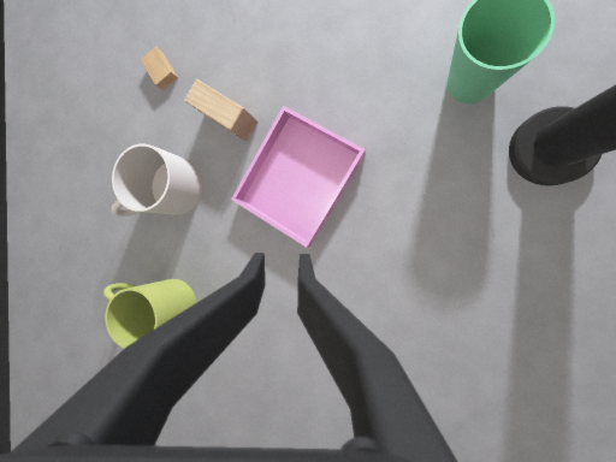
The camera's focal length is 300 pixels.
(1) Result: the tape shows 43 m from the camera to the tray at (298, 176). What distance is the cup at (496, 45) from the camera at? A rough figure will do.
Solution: approximately 35 cm
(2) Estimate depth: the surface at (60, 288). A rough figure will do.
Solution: approximately 53 cm
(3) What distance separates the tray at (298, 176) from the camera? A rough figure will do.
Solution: It looks closer to 43 cm, so I'd double-check that 43 m.
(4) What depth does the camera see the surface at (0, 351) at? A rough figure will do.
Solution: approximately 147 cm
